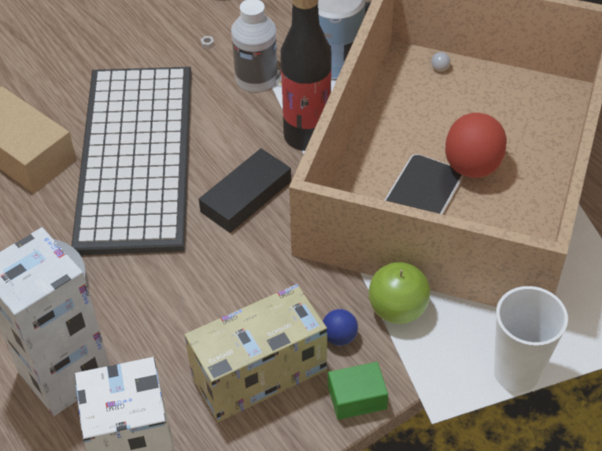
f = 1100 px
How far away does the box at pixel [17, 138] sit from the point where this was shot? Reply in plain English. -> Its depth is about 52.4 inches.
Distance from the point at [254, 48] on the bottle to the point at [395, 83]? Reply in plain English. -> My estimate is 7.7 inches.
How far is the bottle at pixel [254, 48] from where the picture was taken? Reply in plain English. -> 54.8 inches from the camera.
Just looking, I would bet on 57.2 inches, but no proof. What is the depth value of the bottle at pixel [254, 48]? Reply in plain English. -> Close to 54.8 inches.
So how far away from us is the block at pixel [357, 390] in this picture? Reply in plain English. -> Its depth is about 44.5 inches.
